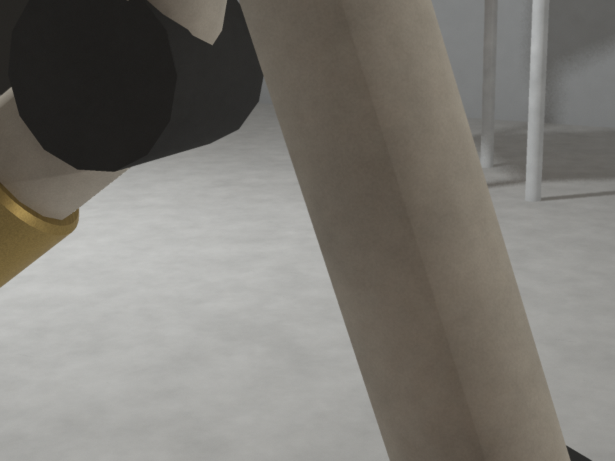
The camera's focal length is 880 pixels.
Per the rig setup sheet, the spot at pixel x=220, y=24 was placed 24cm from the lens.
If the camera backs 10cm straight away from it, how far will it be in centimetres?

34cm

